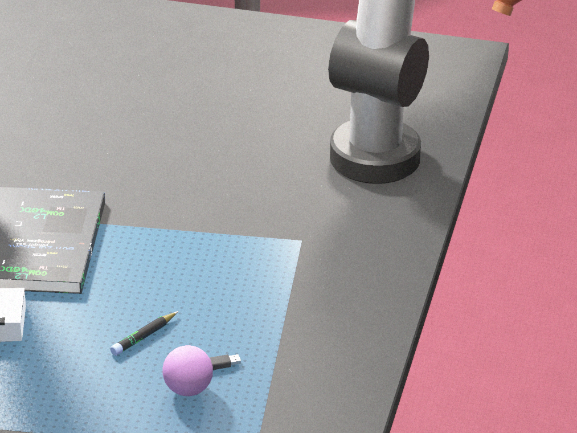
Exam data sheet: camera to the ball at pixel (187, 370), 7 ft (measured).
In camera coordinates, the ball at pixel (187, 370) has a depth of 7 ft.
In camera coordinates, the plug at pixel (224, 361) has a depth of 7.2 ft.
